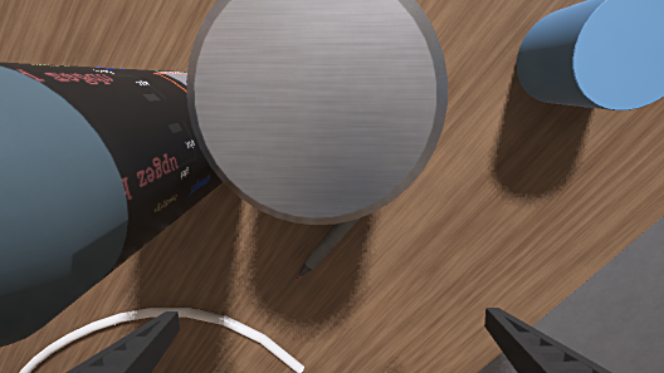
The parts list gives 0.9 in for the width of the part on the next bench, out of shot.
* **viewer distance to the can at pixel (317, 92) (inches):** 3.7
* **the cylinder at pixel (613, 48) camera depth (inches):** 5.6
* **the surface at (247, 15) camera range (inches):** 3.6
